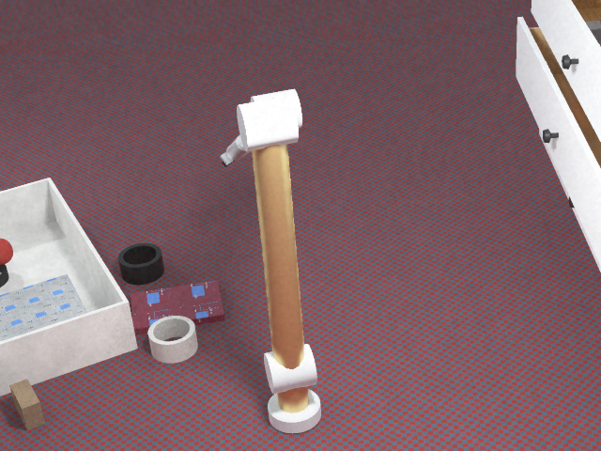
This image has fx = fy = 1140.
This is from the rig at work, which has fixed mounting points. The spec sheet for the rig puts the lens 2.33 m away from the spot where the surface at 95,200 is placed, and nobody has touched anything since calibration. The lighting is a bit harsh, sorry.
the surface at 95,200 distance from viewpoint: 2.33 m
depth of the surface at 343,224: 2.18 m
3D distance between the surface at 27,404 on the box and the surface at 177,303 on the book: 0.35 m
